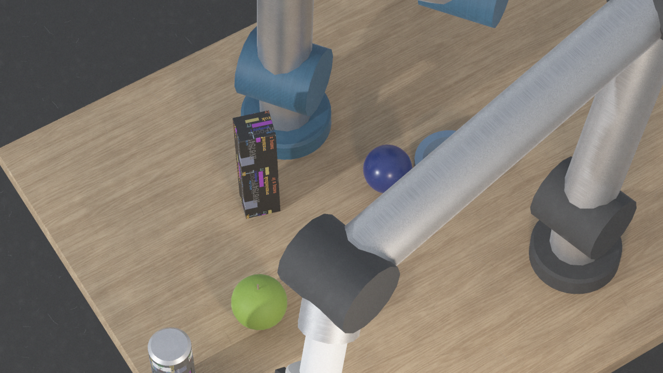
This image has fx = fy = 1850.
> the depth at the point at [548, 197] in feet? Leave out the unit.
7.7
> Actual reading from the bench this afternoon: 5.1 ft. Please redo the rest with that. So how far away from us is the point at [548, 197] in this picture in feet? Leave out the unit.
5.1
